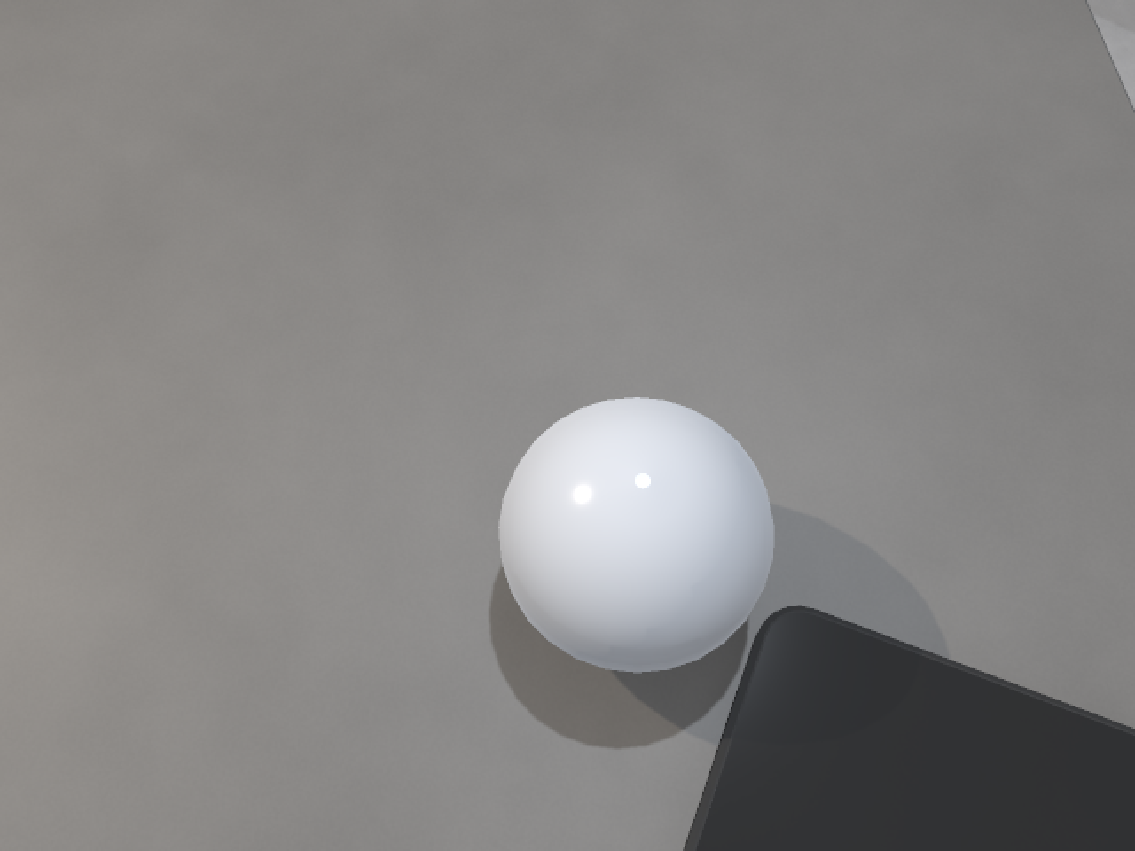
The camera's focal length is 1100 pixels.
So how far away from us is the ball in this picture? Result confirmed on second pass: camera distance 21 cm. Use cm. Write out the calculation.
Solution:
Depth = 21.0 cm (from the question)
There's nothing to calculate: the depth is 21.0 cm.
